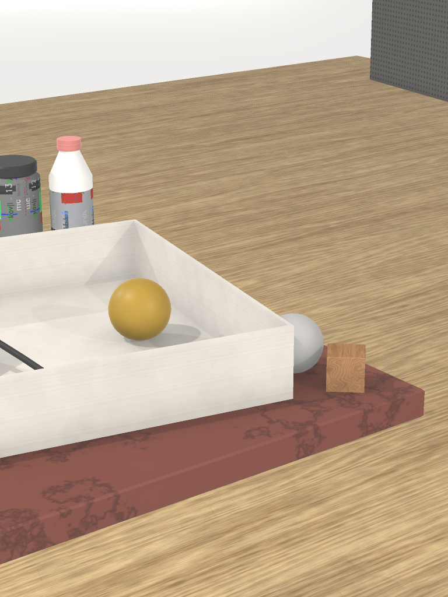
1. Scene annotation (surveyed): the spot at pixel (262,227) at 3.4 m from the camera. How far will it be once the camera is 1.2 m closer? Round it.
2.2 m
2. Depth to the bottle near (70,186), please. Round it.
approximately 1.3 m
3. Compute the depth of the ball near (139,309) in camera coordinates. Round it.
approximately 1.1 m
